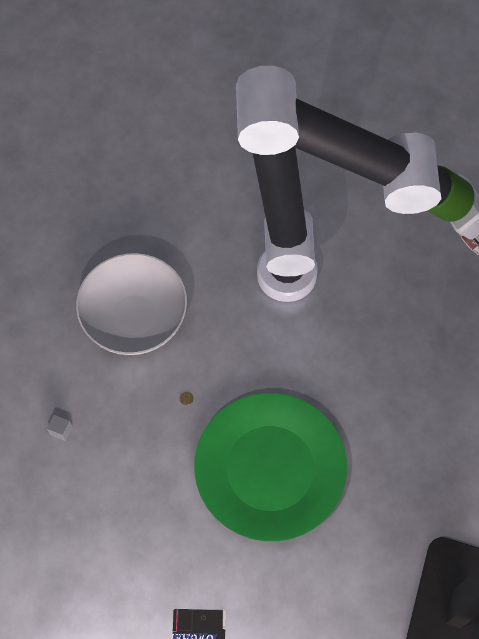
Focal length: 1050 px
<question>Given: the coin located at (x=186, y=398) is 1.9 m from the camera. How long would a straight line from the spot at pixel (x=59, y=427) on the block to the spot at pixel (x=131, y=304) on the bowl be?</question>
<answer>0.28 m</answer>
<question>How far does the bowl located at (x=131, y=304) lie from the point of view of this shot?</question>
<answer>1.97 m</answer>
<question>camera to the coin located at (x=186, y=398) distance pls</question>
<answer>1.9 m</answer>
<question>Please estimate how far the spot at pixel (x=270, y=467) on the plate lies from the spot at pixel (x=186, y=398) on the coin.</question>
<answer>0.2 m</answer>
